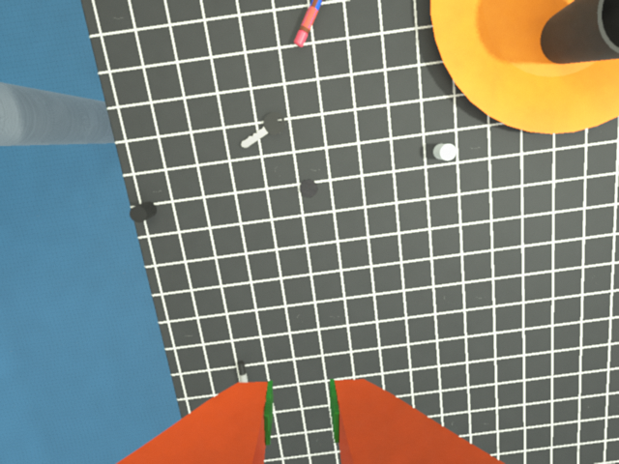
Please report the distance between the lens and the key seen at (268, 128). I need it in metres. 0.385 meters
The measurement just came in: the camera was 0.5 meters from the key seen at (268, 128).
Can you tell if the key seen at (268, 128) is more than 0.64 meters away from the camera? no
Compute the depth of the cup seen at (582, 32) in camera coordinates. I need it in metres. 0.398 meters
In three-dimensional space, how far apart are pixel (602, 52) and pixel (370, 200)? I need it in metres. 0.282 meters
